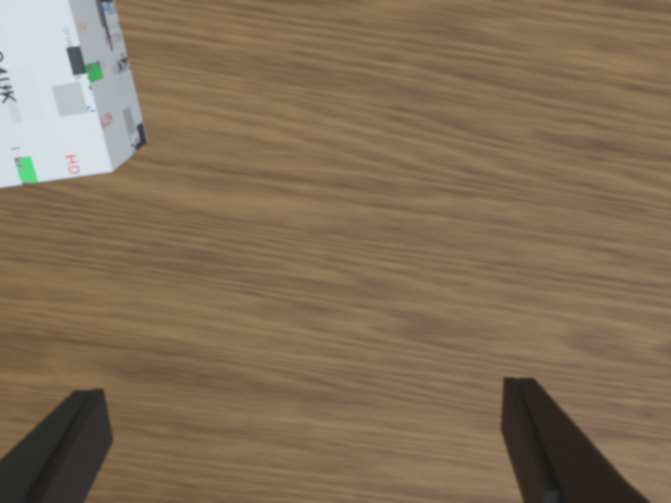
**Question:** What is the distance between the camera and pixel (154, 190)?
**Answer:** approximately 0.33 m

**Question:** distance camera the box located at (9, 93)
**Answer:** approximately 0.26 m

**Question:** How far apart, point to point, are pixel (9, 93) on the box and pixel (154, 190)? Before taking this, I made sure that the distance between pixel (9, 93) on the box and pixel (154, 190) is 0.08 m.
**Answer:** 0.08 m

